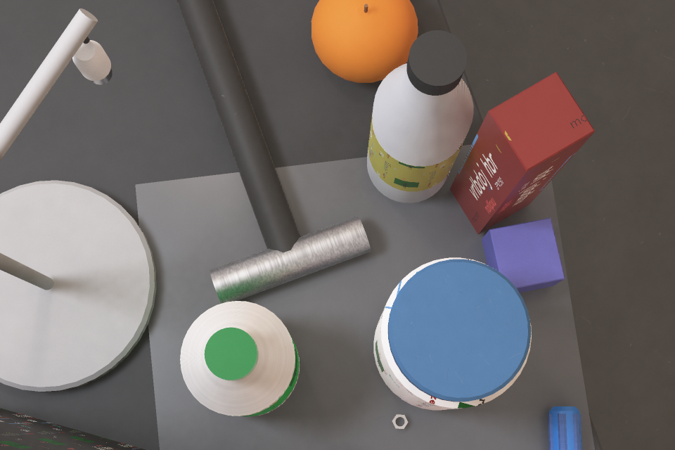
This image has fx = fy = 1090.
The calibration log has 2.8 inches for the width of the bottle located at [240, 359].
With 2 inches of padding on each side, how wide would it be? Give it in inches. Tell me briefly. That would be 6.8 inches.
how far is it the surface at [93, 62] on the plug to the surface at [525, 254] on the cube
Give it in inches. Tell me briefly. Straight line: 12.8 inches.
